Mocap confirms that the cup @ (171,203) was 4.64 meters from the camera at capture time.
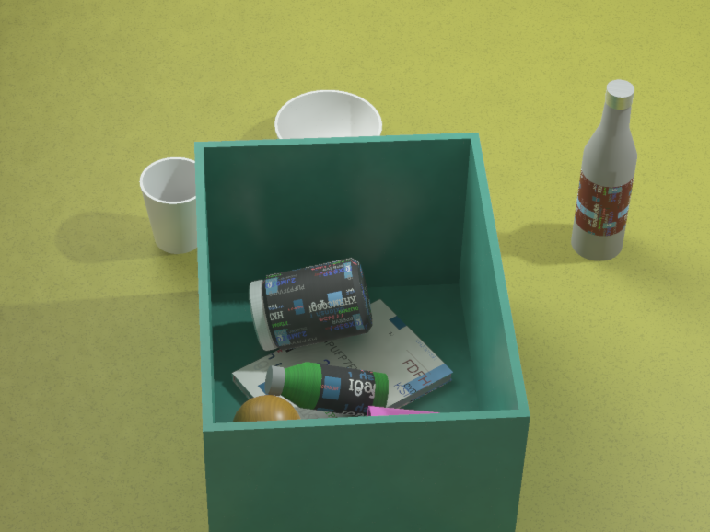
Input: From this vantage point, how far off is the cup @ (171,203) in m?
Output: The answer is 4.64 meters.
